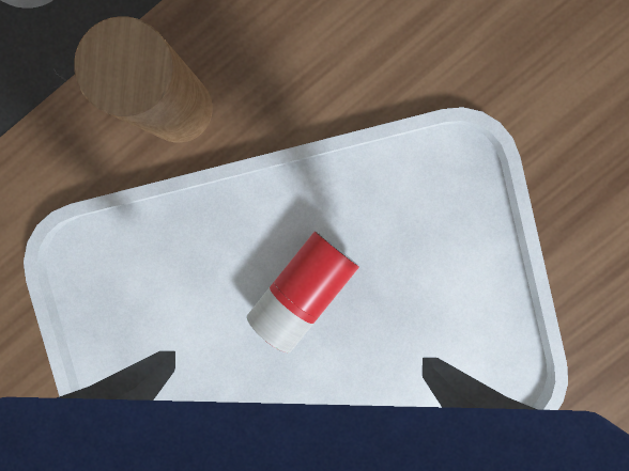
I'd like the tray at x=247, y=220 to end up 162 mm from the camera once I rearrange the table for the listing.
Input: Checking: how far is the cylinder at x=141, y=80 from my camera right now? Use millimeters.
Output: 141 mm
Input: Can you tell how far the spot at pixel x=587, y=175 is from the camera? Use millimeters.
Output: 210 mm
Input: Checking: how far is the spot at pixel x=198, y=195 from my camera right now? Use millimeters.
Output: 204 mm
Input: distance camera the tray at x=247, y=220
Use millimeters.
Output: 205 mm
